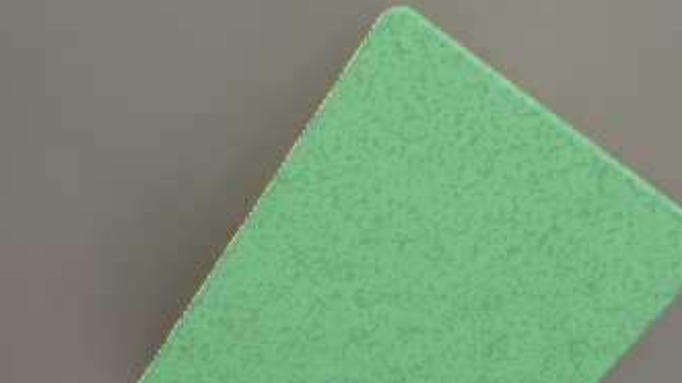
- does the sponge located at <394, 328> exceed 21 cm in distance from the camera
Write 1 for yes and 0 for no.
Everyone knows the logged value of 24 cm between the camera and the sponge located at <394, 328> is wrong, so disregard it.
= 0
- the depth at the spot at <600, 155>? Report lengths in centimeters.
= 11
